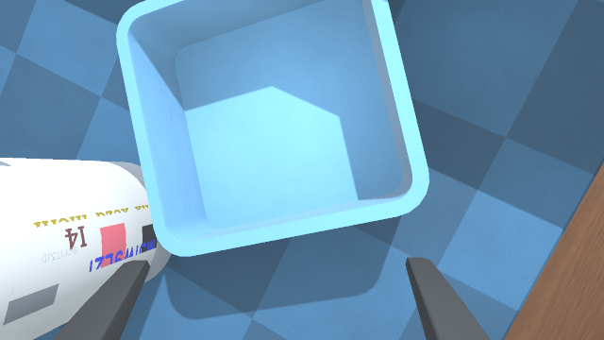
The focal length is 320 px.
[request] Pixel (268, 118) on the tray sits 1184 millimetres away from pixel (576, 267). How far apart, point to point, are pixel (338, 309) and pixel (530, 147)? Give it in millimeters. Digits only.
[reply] 102
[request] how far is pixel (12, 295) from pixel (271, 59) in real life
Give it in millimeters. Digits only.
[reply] 119
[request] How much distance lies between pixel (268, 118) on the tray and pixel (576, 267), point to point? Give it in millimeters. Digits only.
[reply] 1184
